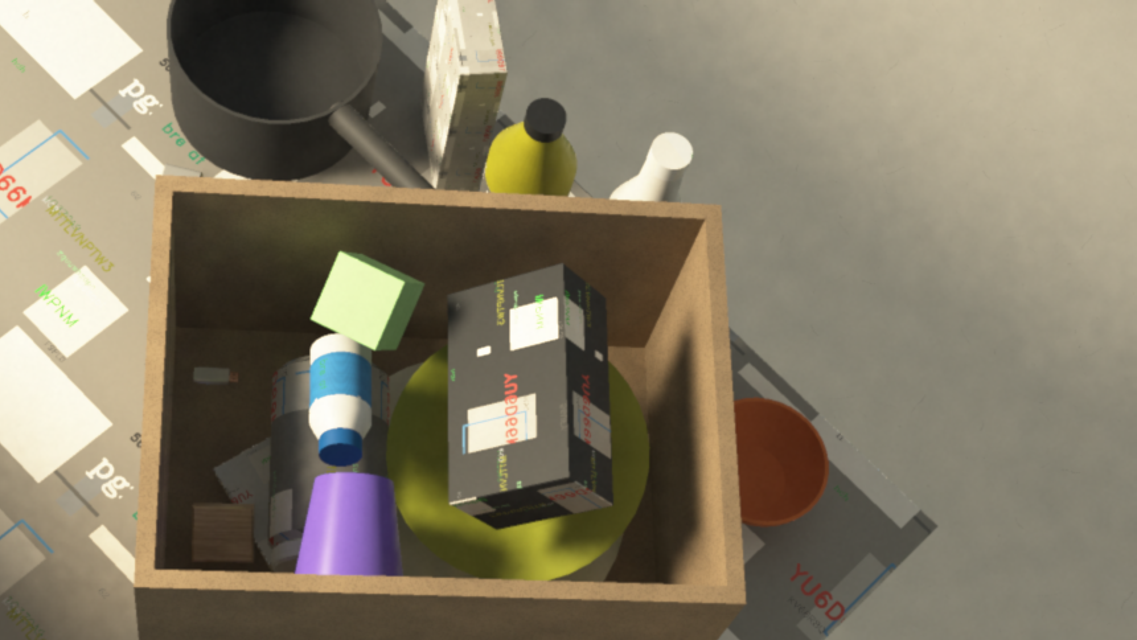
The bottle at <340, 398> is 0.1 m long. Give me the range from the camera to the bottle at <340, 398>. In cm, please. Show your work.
Actual size: about 10.0 cm (given)
Opposite edges: (340, 335), (340, 466)
Size in pixels = 466 - 335 = 131 px
Focal length: about 2060 px
Depth = focal length * actual size / size in pixels = 2060 * 10.0 / 131 = 157.3 cm
